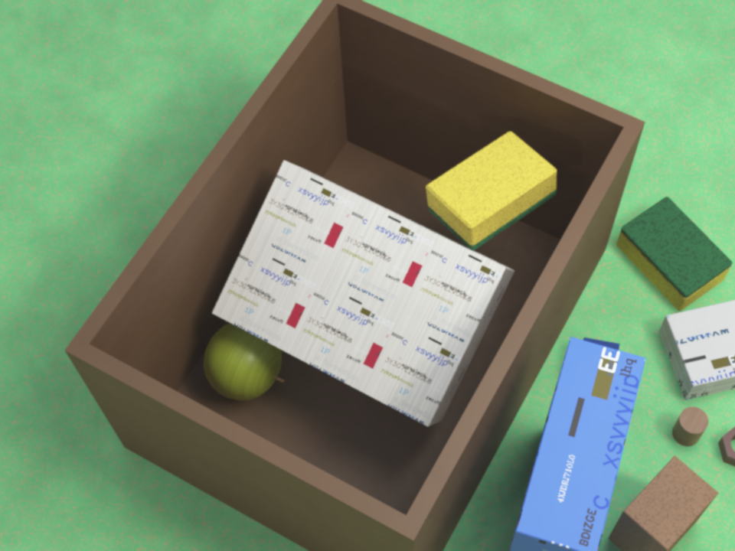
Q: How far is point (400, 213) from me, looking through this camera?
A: Roughly 121.4 cm
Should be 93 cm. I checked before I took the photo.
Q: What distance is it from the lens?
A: 93 cm
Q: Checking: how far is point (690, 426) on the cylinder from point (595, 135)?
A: Roughly 20.9 cm
